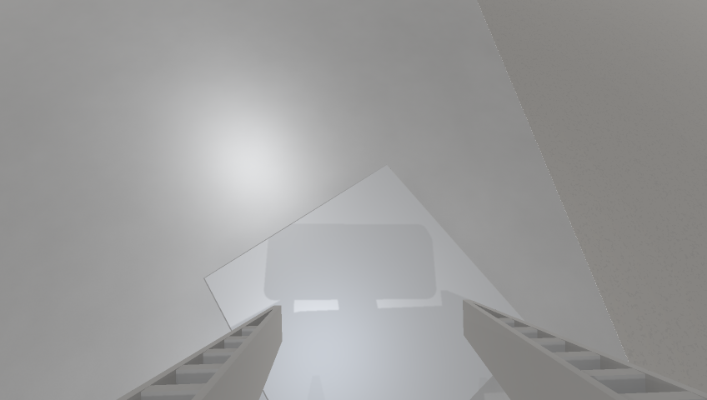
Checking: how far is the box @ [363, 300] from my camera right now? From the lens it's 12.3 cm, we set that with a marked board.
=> 12.3 cm
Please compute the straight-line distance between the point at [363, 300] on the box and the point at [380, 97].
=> 15.3 cm
